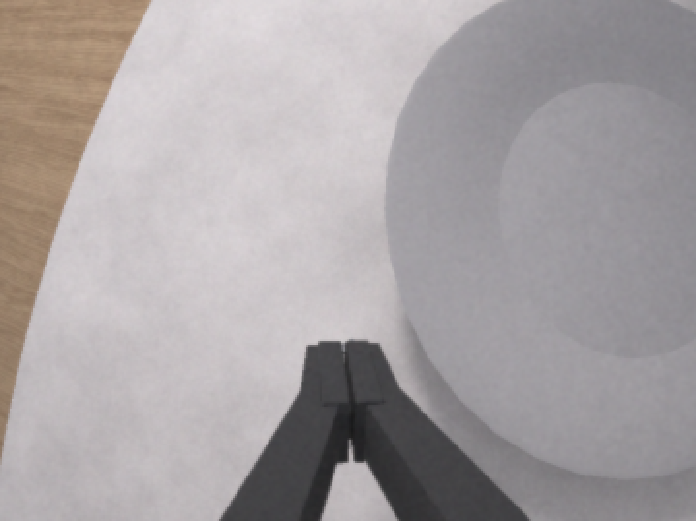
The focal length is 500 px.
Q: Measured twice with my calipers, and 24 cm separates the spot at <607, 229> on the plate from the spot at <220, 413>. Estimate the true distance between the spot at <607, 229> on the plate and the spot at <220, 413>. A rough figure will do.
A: 24 cm
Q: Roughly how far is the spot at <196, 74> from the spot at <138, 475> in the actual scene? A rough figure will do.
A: Roughly 26 cm
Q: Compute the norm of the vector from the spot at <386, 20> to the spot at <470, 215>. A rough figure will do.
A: Roughly 14 cm
